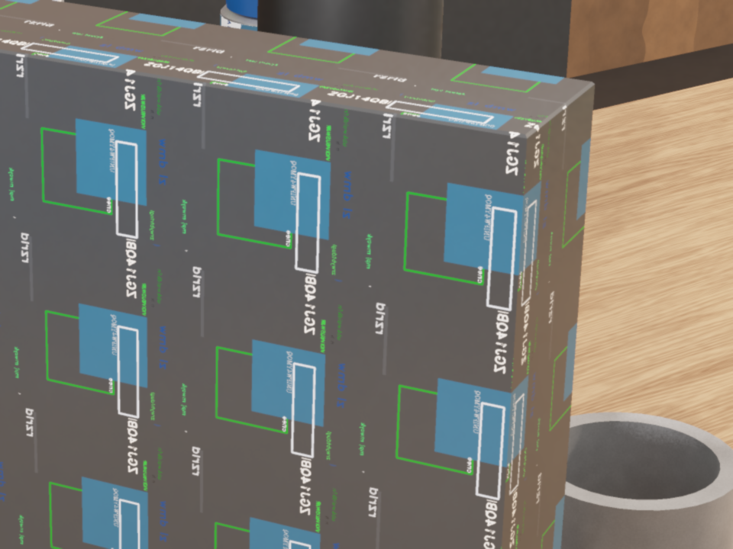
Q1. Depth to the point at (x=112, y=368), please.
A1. 671 millimetres

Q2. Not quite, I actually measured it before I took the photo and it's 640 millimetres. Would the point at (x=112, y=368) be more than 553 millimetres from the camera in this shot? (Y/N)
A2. Y

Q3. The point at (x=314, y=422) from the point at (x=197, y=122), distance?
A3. 90 millimetres

